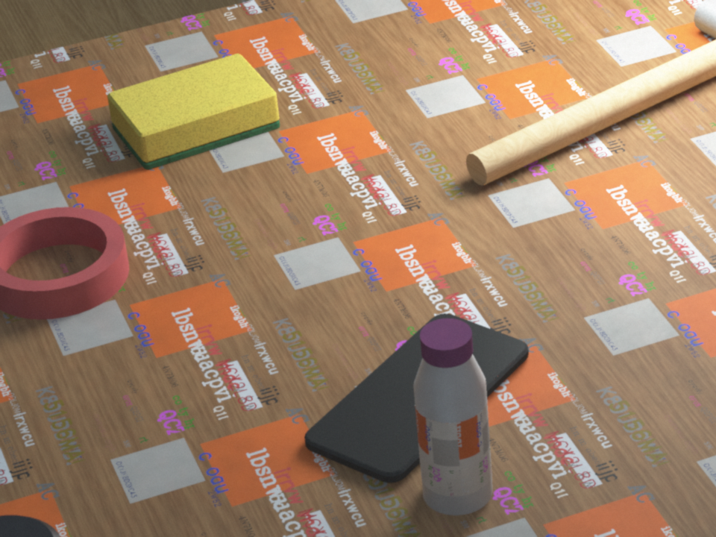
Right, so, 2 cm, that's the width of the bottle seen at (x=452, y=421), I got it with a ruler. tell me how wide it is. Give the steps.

True span: about 2.0 cm, as given
Answer: 2.0 cm
